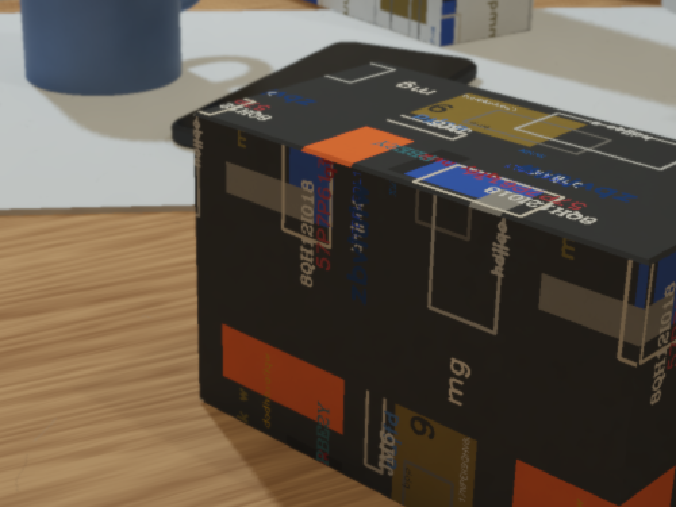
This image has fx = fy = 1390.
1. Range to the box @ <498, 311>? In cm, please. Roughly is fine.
~28 centimeters
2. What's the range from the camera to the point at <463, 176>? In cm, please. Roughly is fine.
~29 centimeters
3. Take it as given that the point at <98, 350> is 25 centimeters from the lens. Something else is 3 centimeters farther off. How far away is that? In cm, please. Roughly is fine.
28 centimeters
